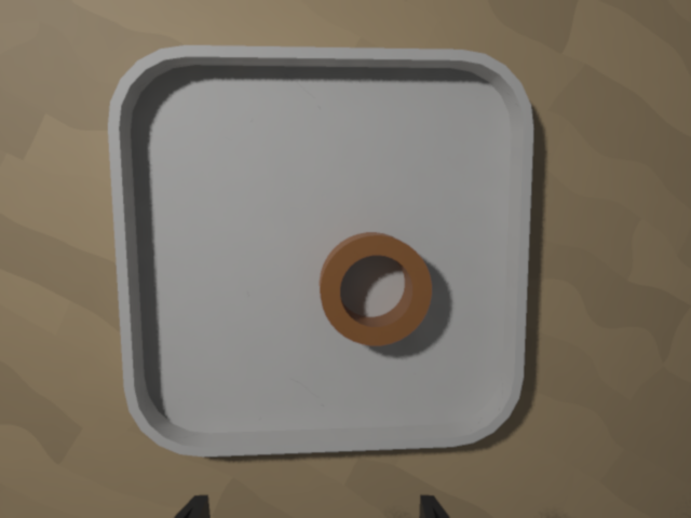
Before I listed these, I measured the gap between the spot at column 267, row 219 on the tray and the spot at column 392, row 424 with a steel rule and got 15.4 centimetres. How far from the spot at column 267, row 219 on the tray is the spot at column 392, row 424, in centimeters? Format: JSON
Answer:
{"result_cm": 15.4}
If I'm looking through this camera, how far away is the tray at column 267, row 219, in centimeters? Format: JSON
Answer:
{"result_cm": 31.1}
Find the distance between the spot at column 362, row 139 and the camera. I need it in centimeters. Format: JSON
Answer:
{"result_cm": 30.9}
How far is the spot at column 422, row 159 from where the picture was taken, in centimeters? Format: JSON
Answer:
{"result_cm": 31.3}
